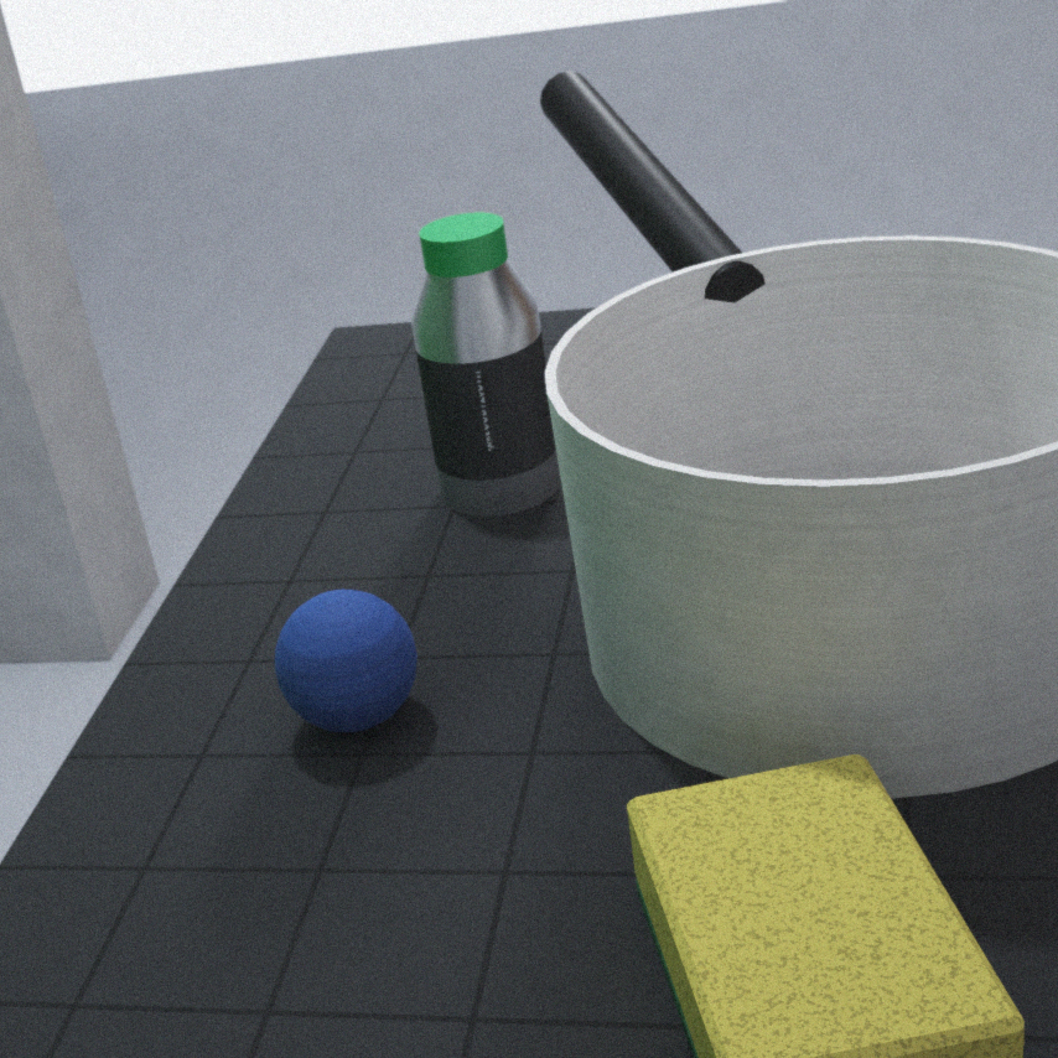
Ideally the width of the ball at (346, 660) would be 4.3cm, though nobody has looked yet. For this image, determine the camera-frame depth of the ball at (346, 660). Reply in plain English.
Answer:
It's about 46cm away.
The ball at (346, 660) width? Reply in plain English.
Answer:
About 4.1cm across.
